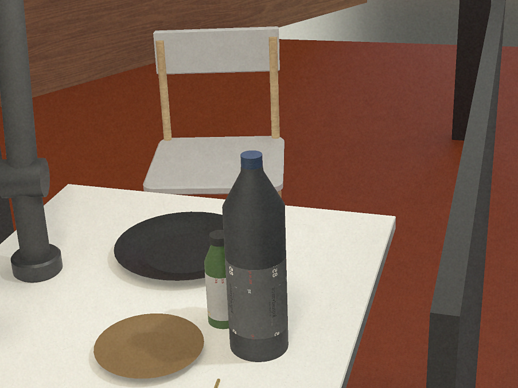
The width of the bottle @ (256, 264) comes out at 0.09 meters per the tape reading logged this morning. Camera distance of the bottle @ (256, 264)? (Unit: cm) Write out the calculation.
Physical size = 9.0 cm (from the question)
Edges: (224, 257), (285, 255)
Size in pixels = sqrt((285 - 224)^2 + (257 - 255)^2) = 61 px
Focal length: about 870 px
Depth = focal length * physical size / size in pixels = 870 * 9.0 / 61 = 128.4 cm
